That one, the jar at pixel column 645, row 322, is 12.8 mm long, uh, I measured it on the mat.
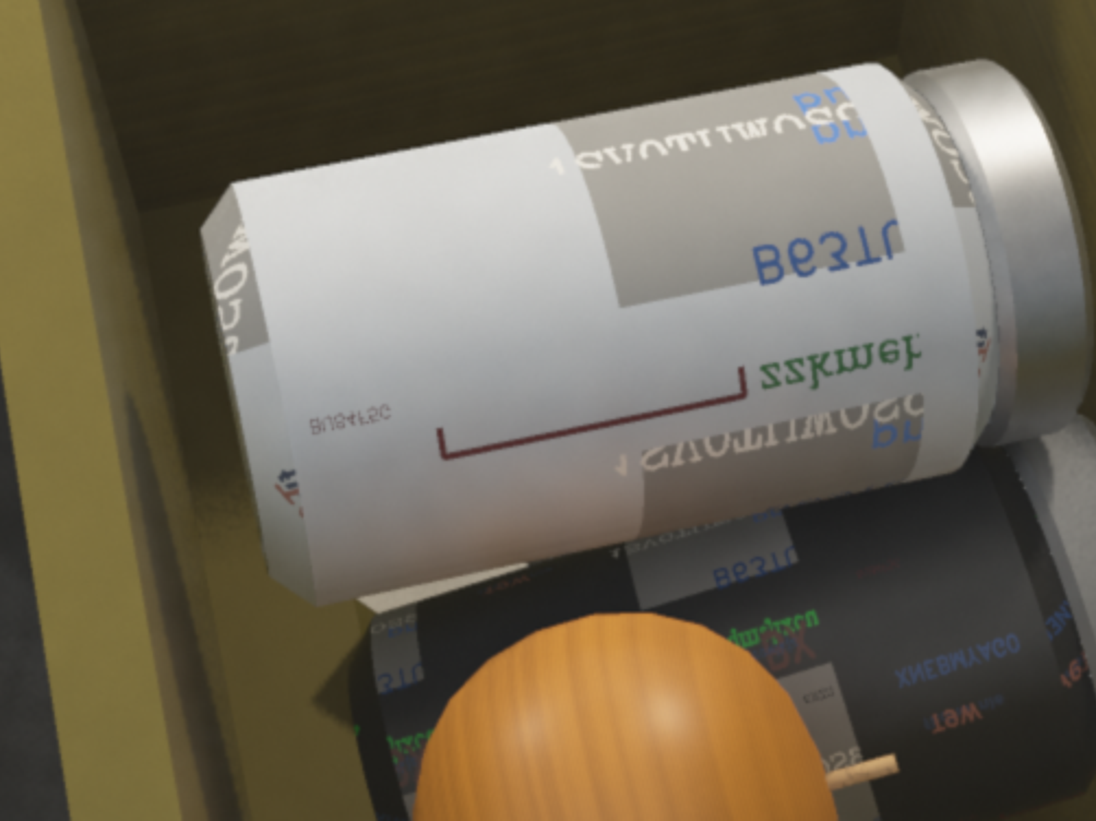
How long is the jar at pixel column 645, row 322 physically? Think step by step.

12.8 mm can't be right, so I'll go by the picture.
Depth ≈ 39.4 cm
Edges: (231, 403), (1081, 233)
Span in pixels = √((1081 − 231)² + (403 − 233)²) = 867 px
Focal length ≈ 2710 px
Real span = depth × span in pixels ÷ focal length = 39.4 × 867 ÷ 2710 = 12.6 cm
